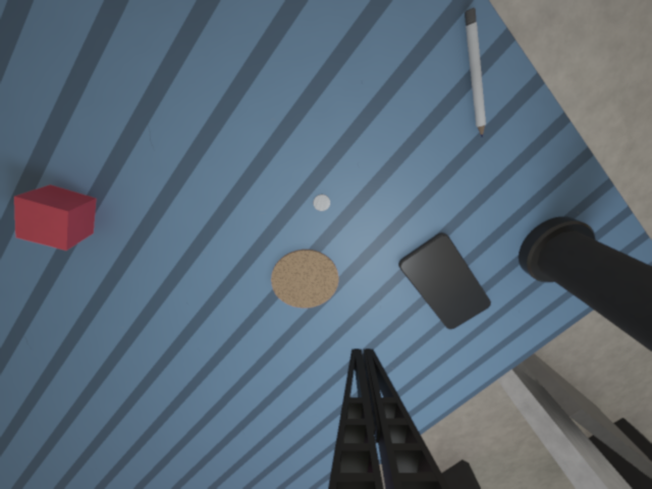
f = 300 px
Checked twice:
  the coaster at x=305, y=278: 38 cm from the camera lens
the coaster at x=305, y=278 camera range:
38 cm
